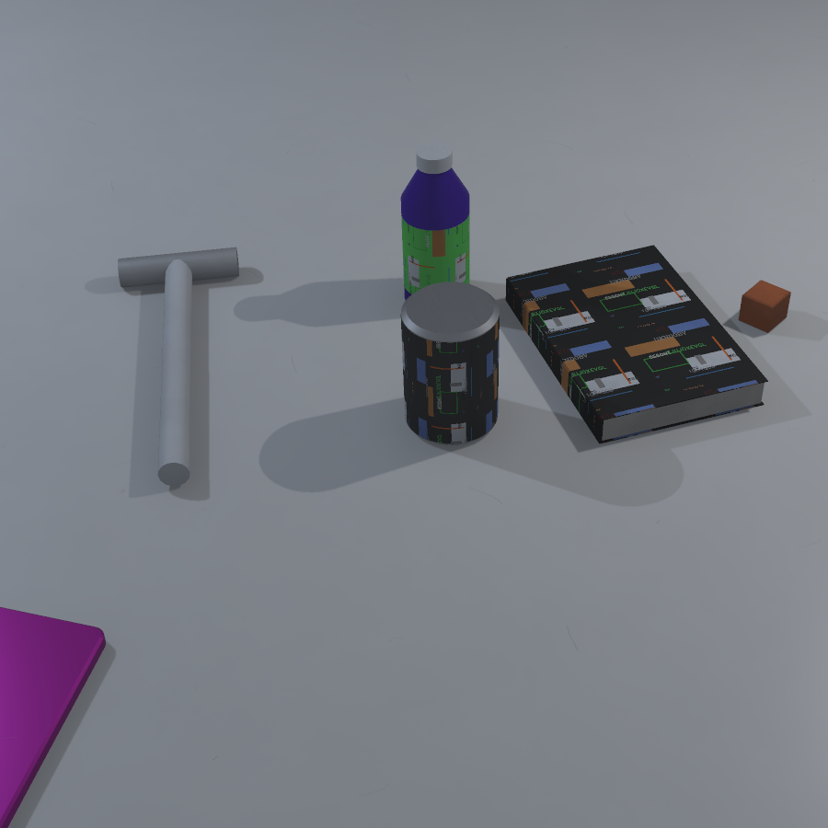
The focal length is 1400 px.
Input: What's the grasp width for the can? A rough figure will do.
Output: 7 centimetres.
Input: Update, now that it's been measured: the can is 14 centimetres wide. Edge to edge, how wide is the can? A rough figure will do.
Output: 14 centimetres.
